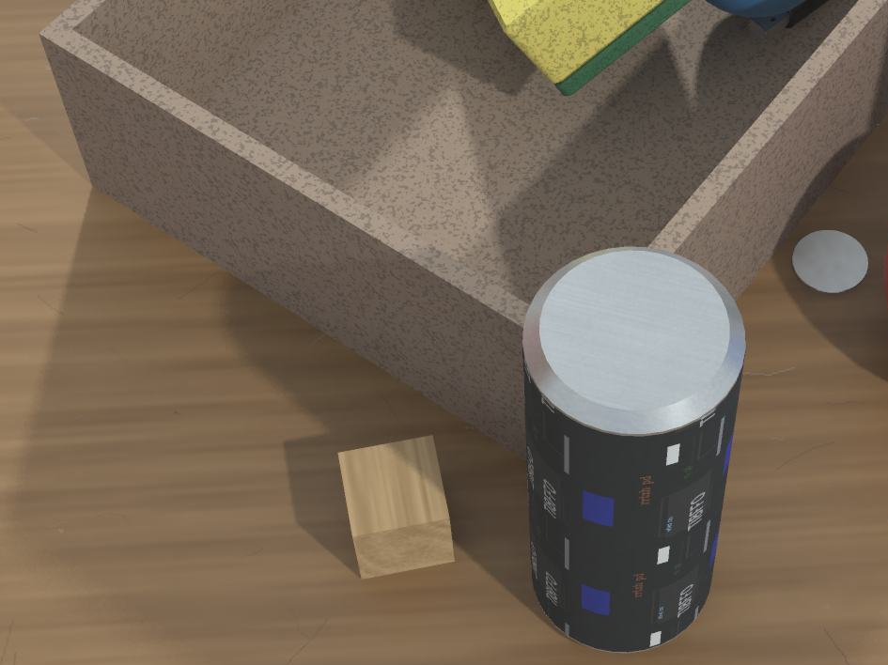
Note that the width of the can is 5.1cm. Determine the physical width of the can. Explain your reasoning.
Physical size = 5.1 cm (from the question)
So the width is 5.1 cm.
